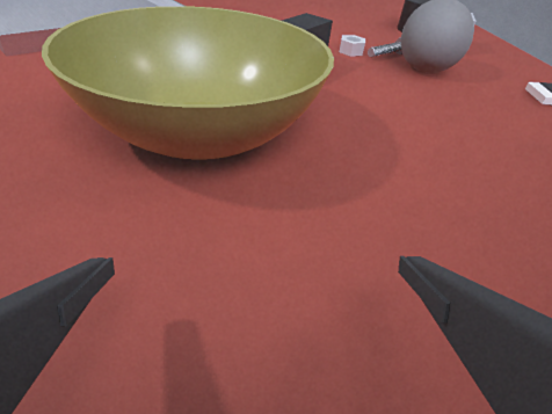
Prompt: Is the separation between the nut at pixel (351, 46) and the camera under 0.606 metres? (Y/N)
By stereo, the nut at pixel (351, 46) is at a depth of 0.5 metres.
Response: Y

